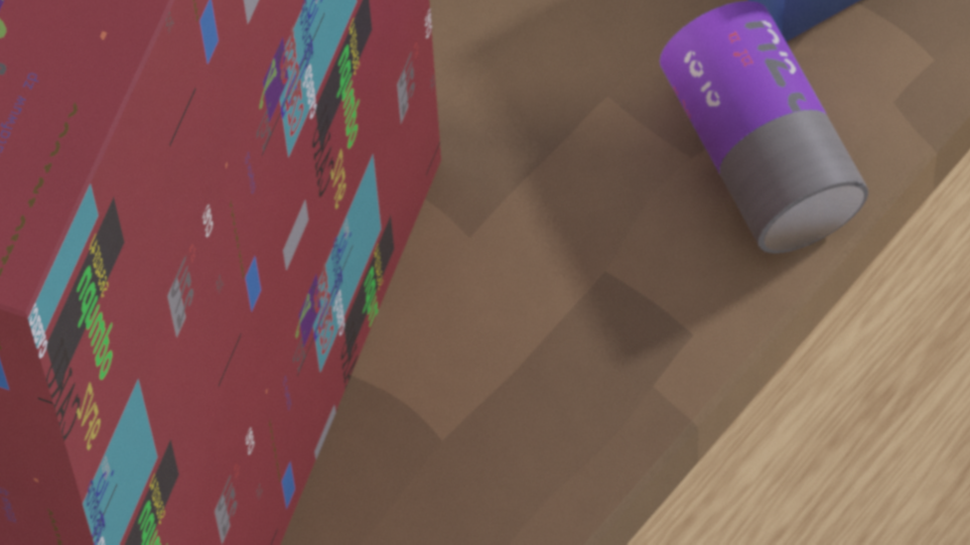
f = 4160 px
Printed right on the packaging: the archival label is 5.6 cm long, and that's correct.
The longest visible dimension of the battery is 6.8 cm.
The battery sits 110.5 cm from the camera.
